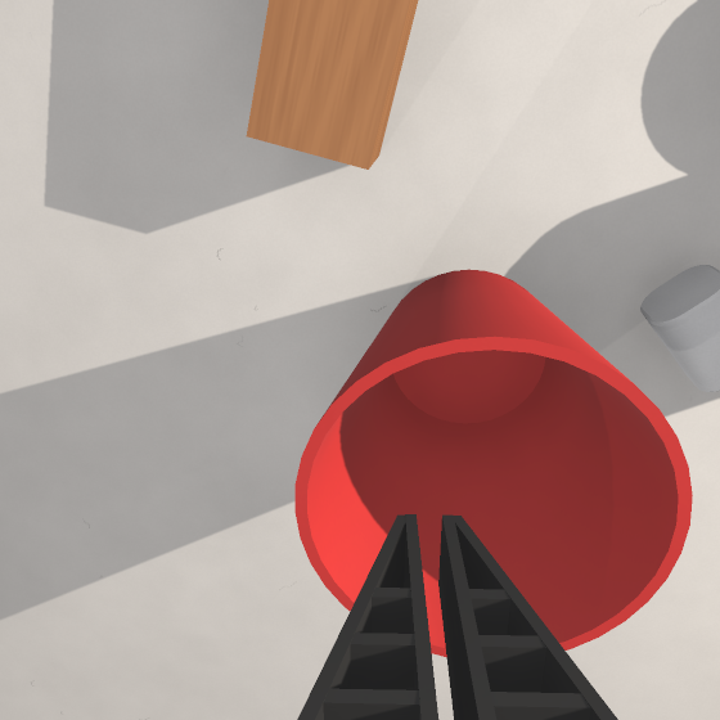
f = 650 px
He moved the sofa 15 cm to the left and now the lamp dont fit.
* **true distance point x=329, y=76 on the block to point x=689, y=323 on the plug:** 13 cm.
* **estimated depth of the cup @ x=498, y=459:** 23 cm.
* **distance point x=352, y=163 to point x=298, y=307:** 7 cm.
